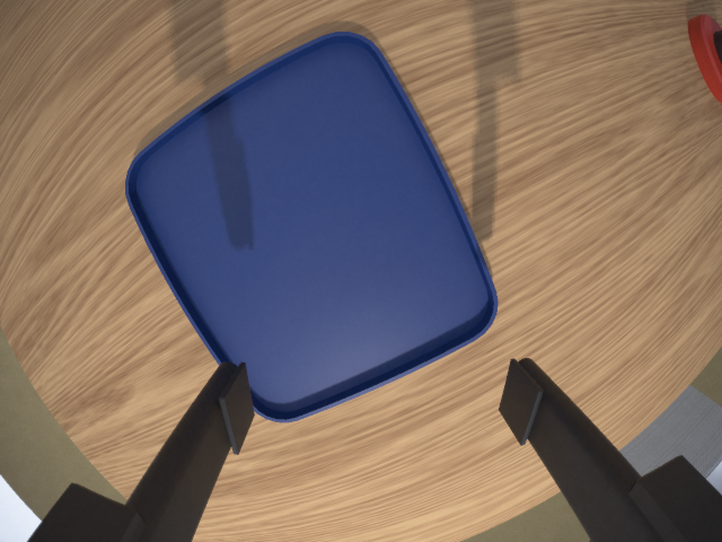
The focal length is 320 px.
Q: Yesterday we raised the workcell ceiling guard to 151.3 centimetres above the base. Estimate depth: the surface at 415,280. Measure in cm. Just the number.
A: 15.2
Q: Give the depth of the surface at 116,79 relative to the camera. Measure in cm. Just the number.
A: 12.3
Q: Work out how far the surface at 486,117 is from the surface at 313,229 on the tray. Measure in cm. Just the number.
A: 10.3
